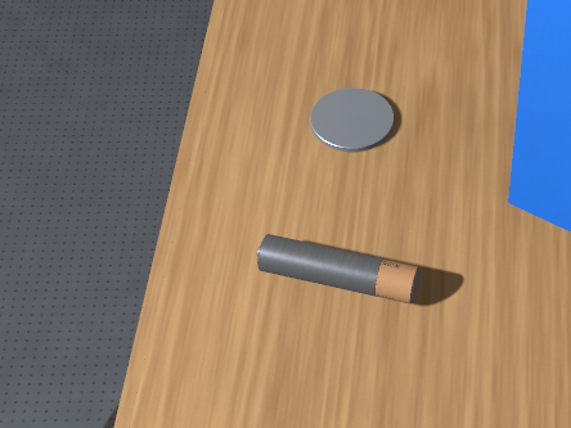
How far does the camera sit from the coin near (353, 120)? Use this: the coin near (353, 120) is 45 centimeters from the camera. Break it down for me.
Distance from the camera = 45.0 cm (given)
Answer: 45.0 cm
